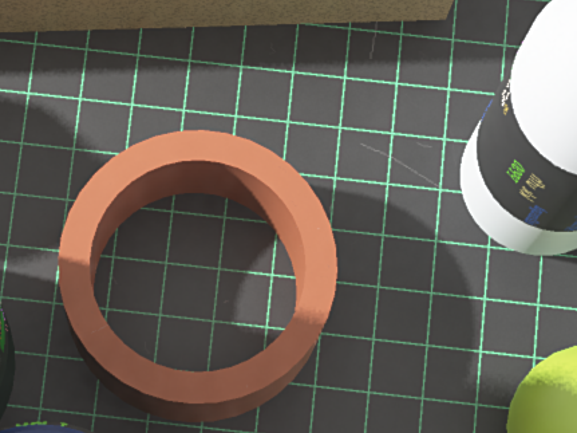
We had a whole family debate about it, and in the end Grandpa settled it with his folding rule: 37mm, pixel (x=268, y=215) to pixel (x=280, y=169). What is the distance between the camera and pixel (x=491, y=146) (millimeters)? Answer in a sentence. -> The camera is 723mm from pixel (x=491, y=146).
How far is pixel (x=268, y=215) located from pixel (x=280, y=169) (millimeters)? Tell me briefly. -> 37mm, going by the figure you gave.
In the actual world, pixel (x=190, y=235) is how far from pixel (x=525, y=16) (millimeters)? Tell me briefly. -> Straight line: 155mm.
